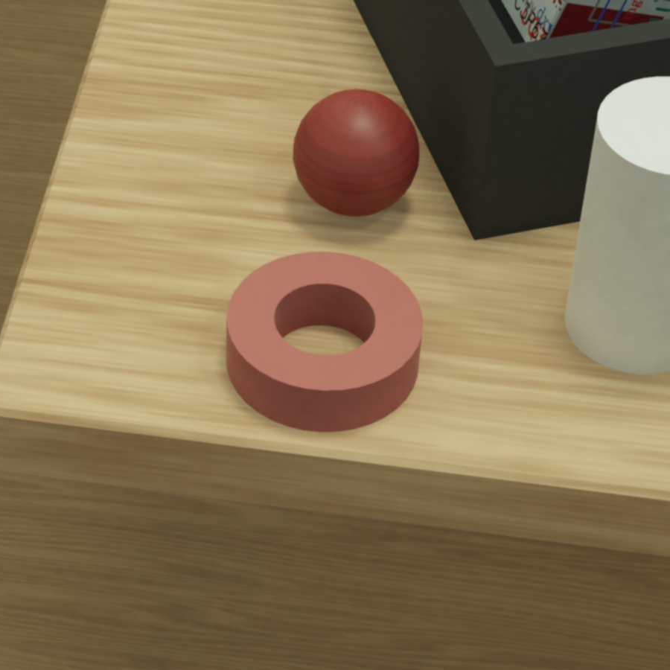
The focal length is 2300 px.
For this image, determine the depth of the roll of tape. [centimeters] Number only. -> 70.4
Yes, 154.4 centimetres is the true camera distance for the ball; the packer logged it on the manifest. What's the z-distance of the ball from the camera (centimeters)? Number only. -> 154.4
